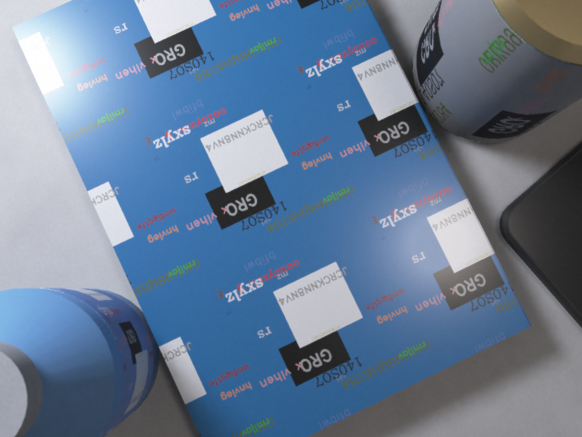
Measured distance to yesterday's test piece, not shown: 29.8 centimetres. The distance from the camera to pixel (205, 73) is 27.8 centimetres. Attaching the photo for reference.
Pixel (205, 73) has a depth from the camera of 27.8 centimetres.
